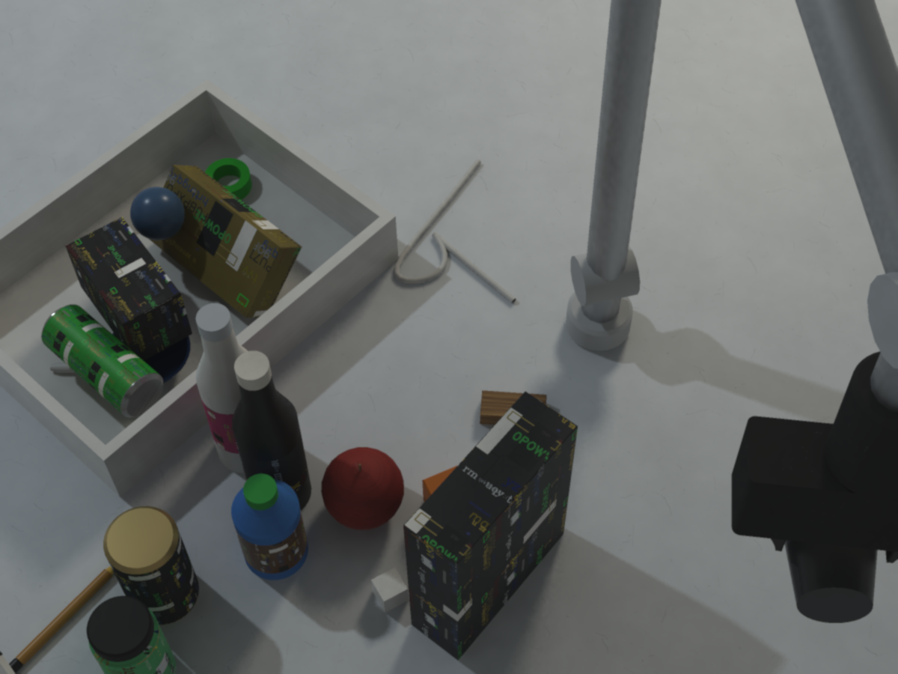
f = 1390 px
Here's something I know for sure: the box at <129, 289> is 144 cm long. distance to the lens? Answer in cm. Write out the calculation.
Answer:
144 cm can't be right, so I'll go by the picture.
True size ≈ 14.4 cm
Endpoints: (90, 233), (170, 345)
Size in the image = √((170 − 90)² + (345 − 233)²) = 138 px
Depth = focal length × true size ÷ size in the image = 1390 × 14.4 ÷ 138 = 145.0 cm
